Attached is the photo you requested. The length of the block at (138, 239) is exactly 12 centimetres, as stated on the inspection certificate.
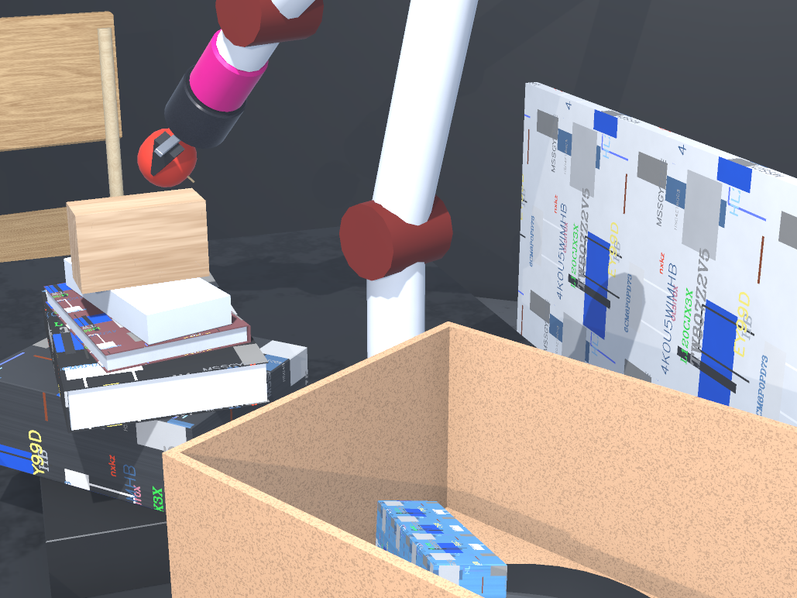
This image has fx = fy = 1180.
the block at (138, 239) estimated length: 12 centimetres
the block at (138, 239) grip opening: 8.1 centimetres
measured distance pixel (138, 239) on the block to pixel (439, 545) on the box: 39.3 centimetres
